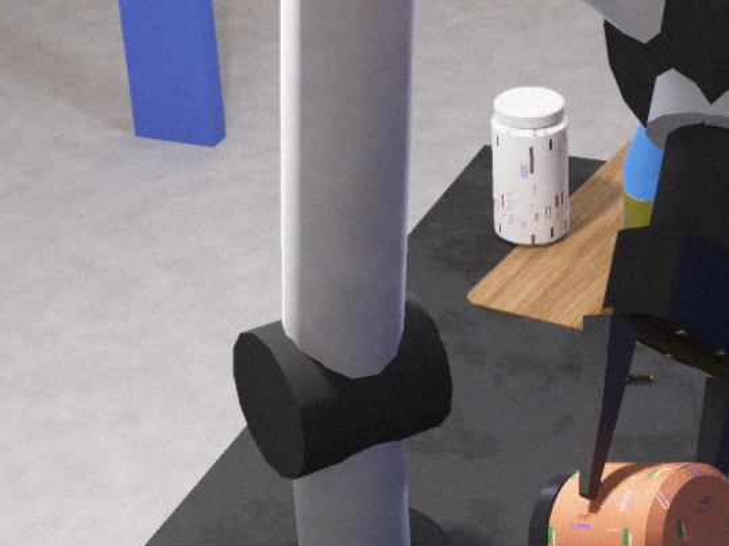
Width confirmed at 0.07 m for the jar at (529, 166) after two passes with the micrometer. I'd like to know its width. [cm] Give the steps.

Physical size = 7.0 cm (given)
Answer: 7.0 cm
